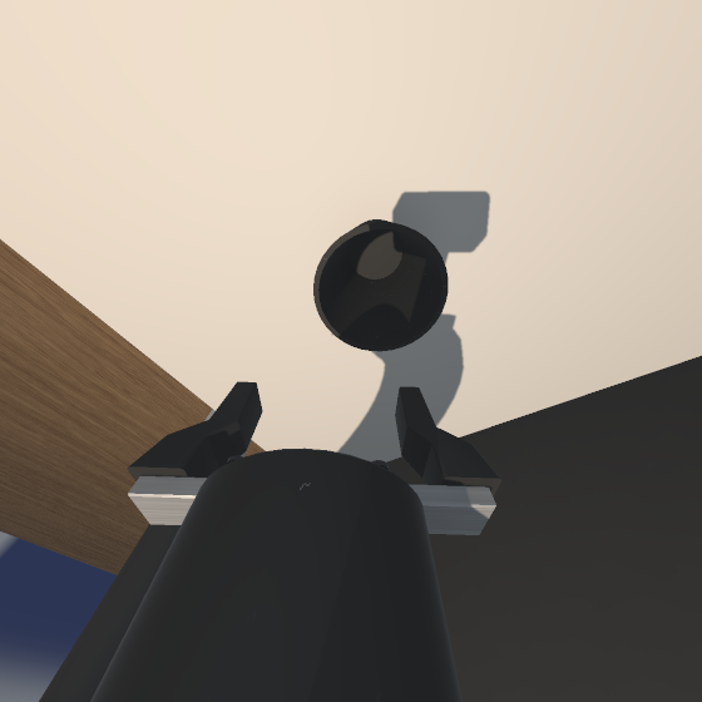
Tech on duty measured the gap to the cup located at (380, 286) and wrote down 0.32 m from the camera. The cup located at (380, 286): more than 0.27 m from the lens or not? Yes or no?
Yes
